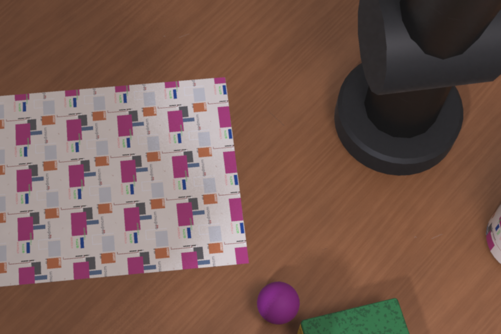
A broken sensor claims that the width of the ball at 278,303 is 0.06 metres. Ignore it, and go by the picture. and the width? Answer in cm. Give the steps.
Distance from the camera ≈ 88.6 cm
Endpoints: (257, 303), (299, 303)
Span in the image = 299 - 257 = 42 px
Focal length ≈ 960 px
True span = distance from the camera * span in the image / focal length = 88.6 * 42 / 960 = 3.9 cm
